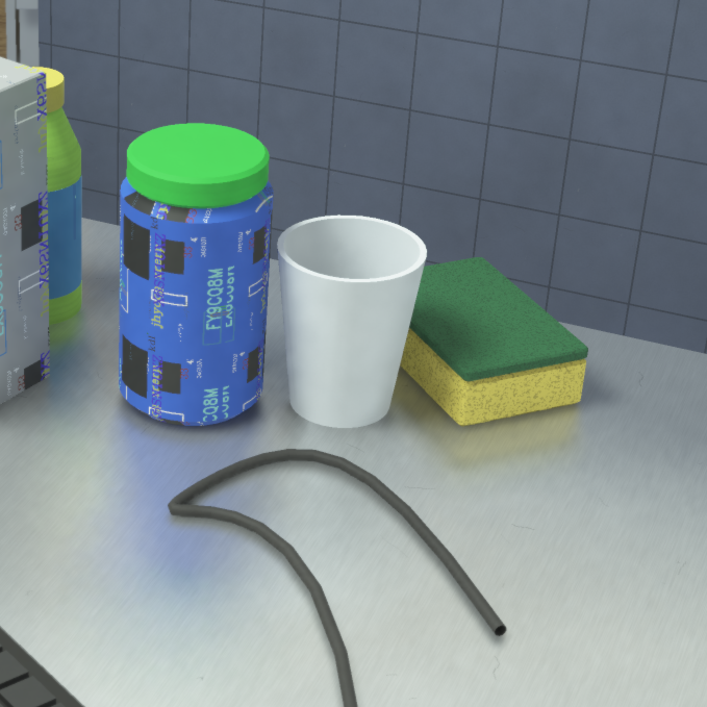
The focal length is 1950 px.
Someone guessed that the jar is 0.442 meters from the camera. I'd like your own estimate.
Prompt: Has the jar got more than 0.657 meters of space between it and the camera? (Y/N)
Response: Y

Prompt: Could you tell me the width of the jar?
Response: 0.068 meters

